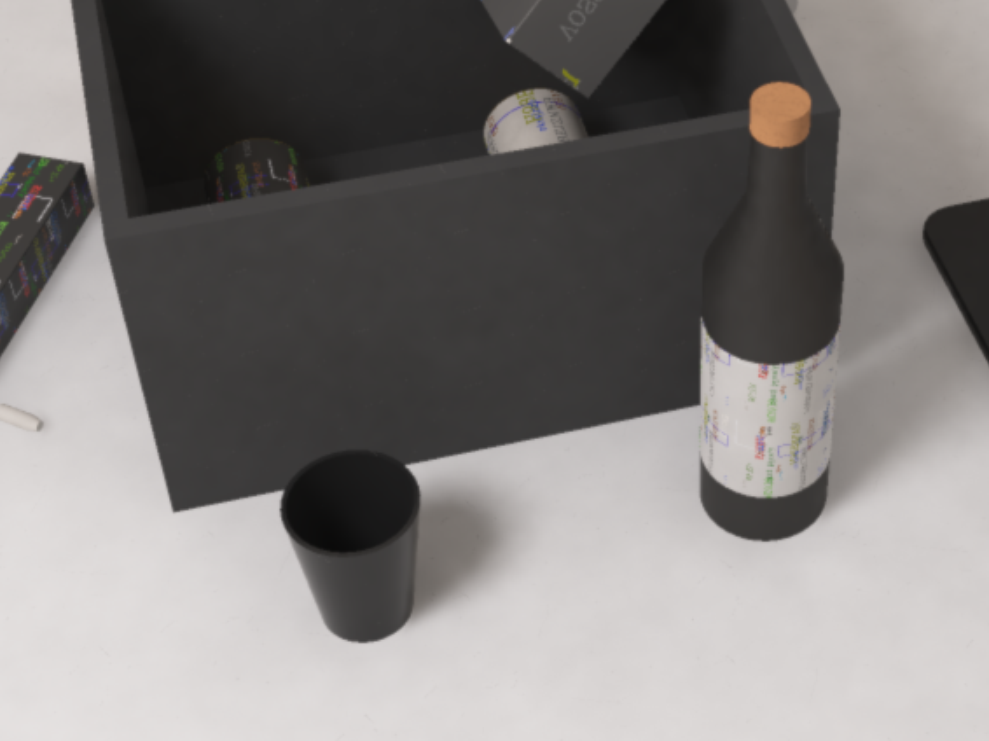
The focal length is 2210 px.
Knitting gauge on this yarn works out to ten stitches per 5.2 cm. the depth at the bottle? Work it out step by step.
Physical size ≈ 7.3 cm
Endpoints: (703, 310), (839, 313)
Size in the image = √((839 − 703)² + (313 − 310)²) = 136 px
Depth = focal length × physical size / size in the image = 2210 × 7.3 / 136 = 118.6 cm
